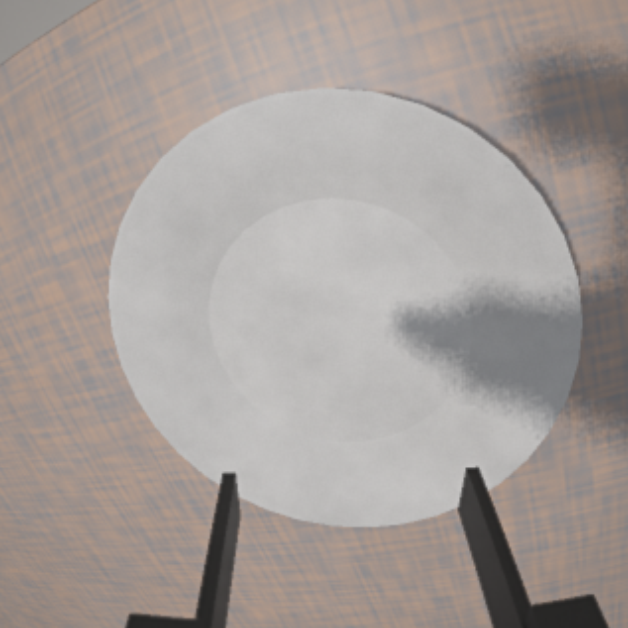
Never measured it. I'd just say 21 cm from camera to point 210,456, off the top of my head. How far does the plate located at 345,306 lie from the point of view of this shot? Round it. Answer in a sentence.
The camera is separated from the plate located at 345,306 by 25 cm.
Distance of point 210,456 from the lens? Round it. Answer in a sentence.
The depth of point 210,456 is 29 cm.
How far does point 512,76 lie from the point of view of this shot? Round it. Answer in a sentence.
The camera sees point 512,76 at a depth of 20 cm.
